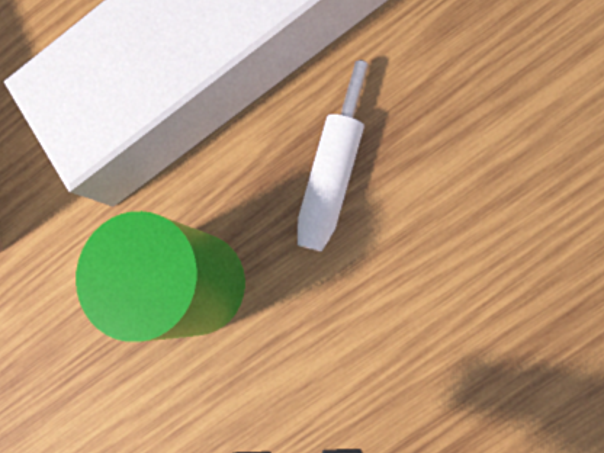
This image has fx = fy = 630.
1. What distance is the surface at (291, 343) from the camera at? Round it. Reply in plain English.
Along the camera's viewing axis, the surface at (291, 343) is 0.18 meters out.
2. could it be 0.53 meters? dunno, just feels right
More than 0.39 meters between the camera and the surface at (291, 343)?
no
